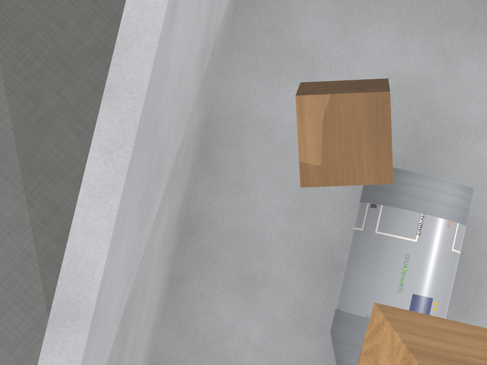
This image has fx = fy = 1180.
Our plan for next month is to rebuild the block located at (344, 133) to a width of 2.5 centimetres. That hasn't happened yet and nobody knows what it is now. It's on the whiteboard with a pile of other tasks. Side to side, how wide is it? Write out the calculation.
Distance from the camera ≈ 41.9 cm
Edge pixels: (297, 135), (391, 131)
Span in pixels = √((391 - 297)² + (135 - 131)²) = 94 px
Real span = distance from the camera × span in pixels / focal length = 41.9 × 94 / 1180 = 3.3 cm
